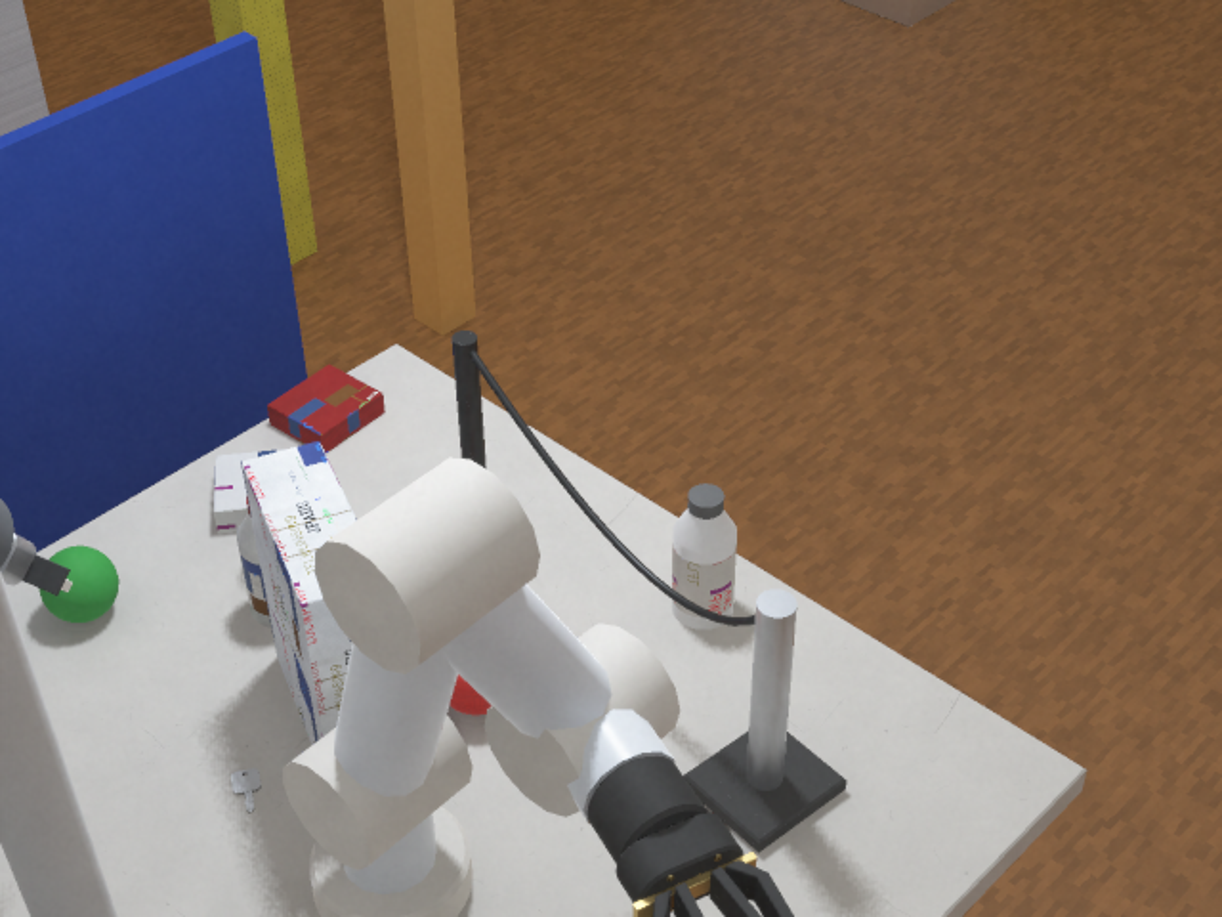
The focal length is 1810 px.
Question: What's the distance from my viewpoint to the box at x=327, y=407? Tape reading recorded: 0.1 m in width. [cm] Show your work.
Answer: Physical size ~ 10.0 cm (as stated)
Edges: (287, 435), (363, 384)
Size in the image = sqrt((363 - 287)**2 + (435 - 384)**2) = 92 px
Depth = focal length * physical size / size in the image = 1810 * 10.0 / 92 = 196.7 cm
